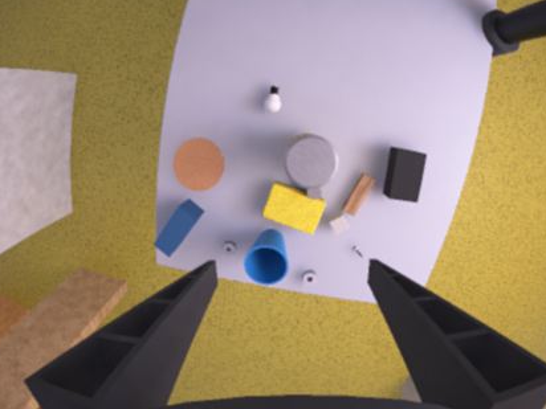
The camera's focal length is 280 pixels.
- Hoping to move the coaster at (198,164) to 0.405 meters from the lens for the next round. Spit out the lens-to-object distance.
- 0.456 meters
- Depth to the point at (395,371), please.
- 1.521 meters
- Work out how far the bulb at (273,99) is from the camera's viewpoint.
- 0.402 meters
